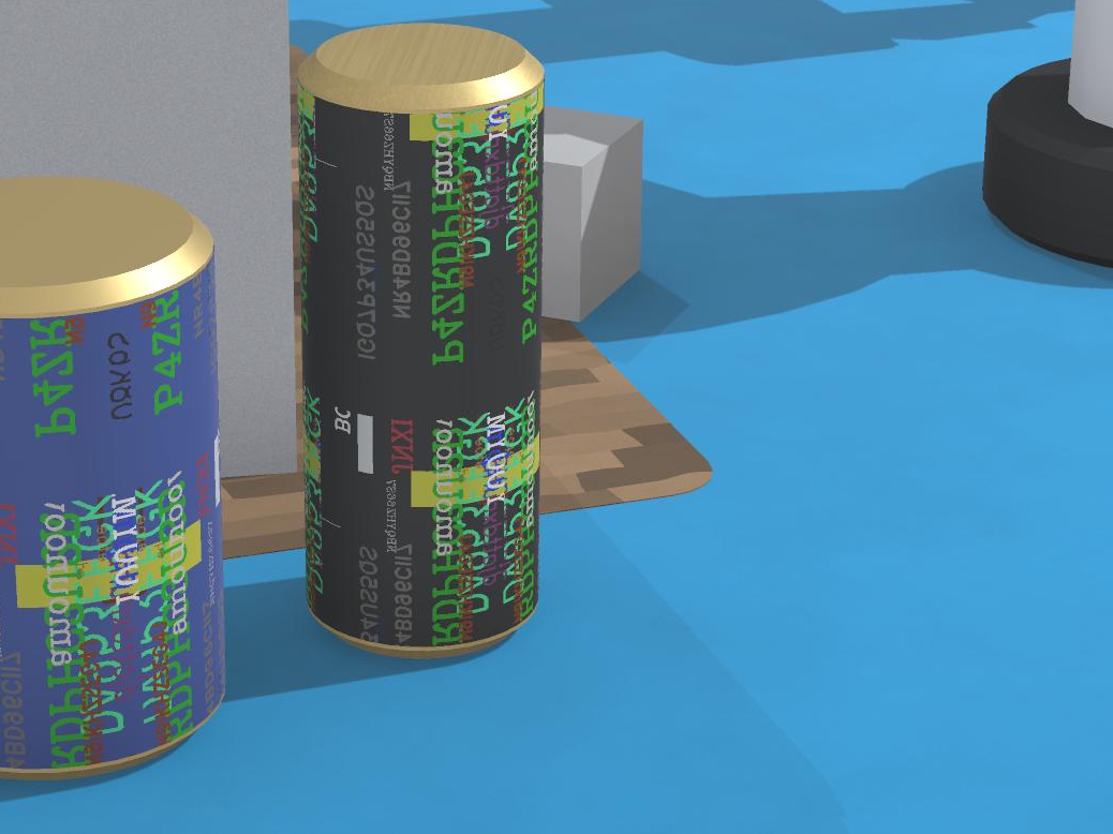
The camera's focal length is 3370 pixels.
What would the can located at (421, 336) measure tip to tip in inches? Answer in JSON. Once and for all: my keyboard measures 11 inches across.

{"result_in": 6}

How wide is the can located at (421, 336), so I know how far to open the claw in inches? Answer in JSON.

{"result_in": 2}

